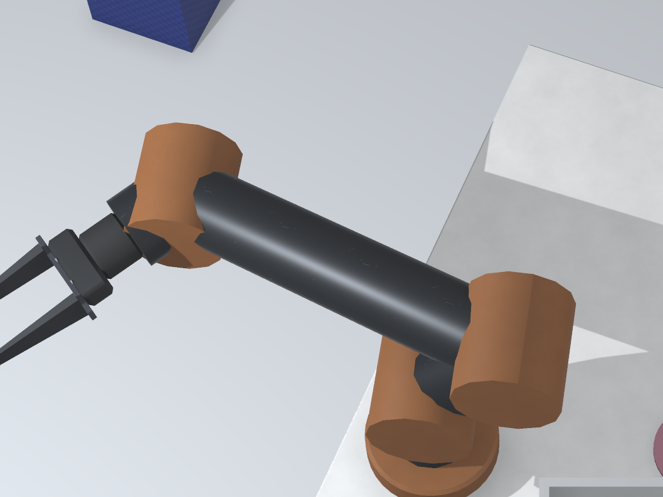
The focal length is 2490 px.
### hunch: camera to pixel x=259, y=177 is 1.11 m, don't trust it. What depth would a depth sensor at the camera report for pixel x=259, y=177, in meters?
3.65 m

